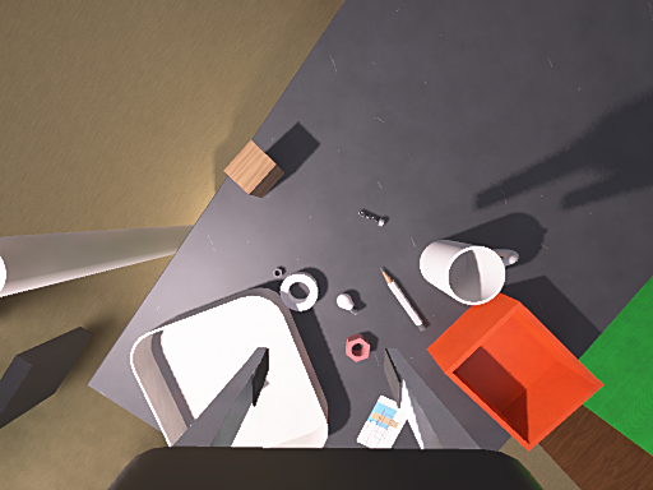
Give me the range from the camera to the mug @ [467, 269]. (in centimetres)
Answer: Around 37.7 centimetres
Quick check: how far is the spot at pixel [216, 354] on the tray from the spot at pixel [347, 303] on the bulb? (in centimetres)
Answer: Around 21.5 centimetres
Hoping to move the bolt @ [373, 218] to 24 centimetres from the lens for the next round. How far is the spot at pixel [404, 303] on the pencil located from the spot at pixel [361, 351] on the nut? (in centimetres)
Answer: Around 9.8 centimetres
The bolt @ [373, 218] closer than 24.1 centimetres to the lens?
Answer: No
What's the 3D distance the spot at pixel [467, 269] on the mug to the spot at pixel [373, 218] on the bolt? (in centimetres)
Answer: Around 15.4 centimetres
